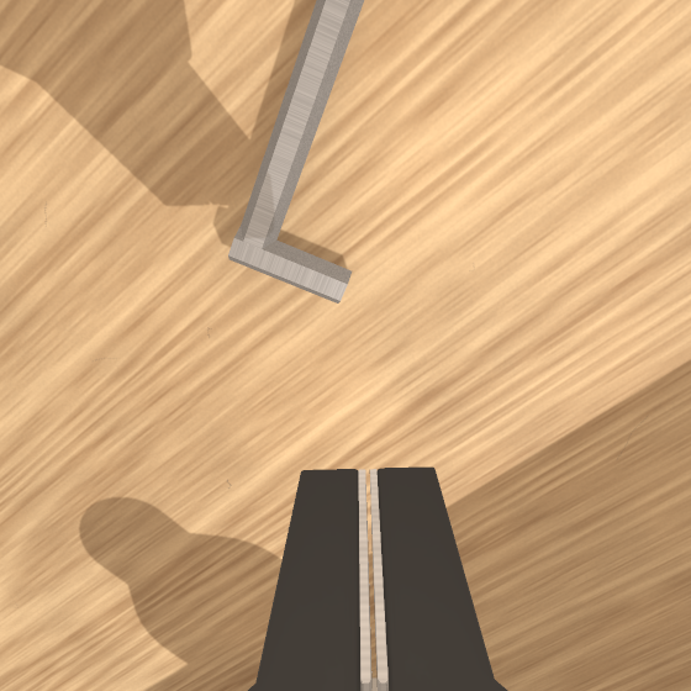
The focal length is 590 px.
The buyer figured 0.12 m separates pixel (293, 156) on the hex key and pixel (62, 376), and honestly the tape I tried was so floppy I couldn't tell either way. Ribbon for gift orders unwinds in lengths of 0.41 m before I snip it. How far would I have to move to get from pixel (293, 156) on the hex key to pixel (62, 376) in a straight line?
about 0.09 m
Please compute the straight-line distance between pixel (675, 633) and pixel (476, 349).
about 0.121 m
